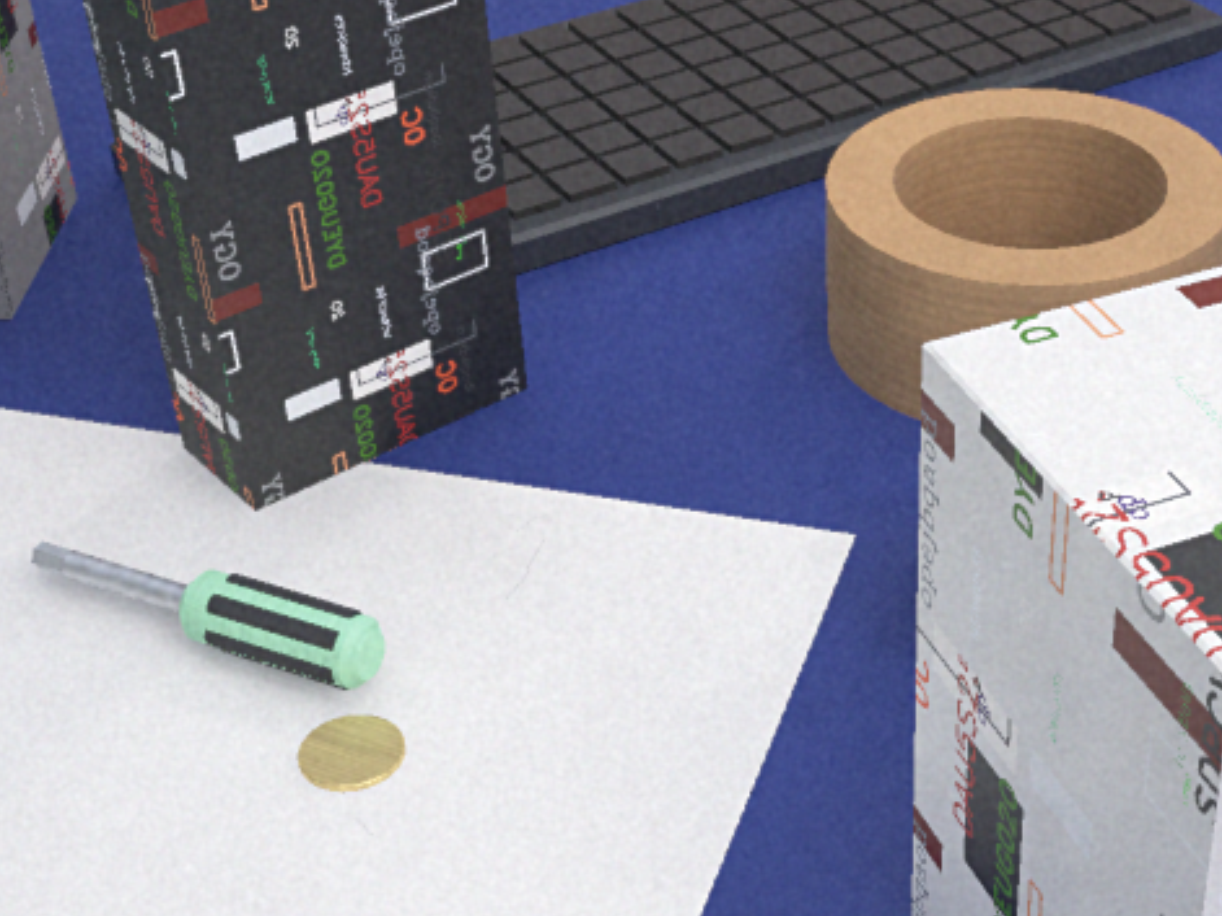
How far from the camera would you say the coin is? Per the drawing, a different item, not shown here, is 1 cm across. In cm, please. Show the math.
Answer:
True size ≈ 2.4 cm
Endpoints: (299, 752), (403, 752)
Size in pixels = 403 − 299 = 104 px
Focal length ≈ 2250 px
Depth = focal length × true size / size in pixels = 2250 × 2.4 / 104 = 51.9 cm
